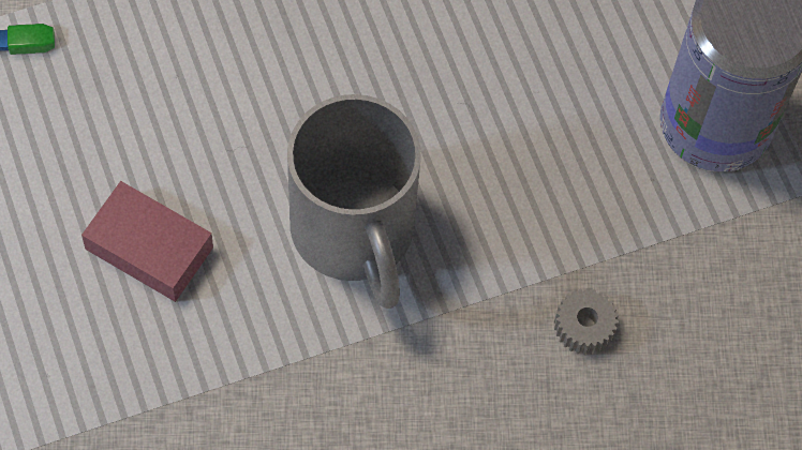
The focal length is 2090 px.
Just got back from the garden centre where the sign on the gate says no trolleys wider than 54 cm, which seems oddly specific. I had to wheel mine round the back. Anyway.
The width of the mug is 7 cm.
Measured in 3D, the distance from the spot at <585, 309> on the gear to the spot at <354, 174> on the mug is 15 cm.
